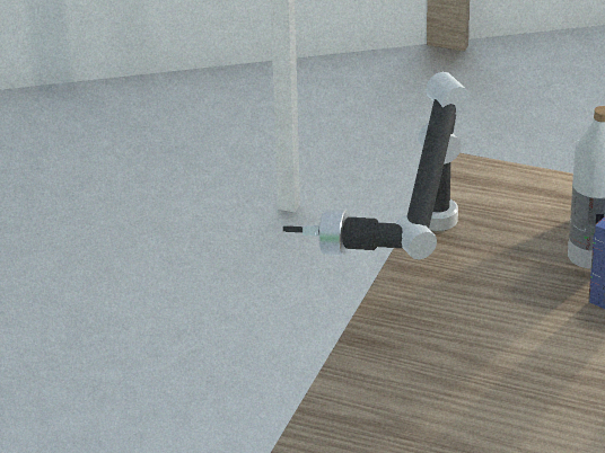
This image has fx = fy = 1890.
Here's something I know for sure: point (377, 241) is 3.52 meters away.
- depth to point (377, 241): 3.52 meters
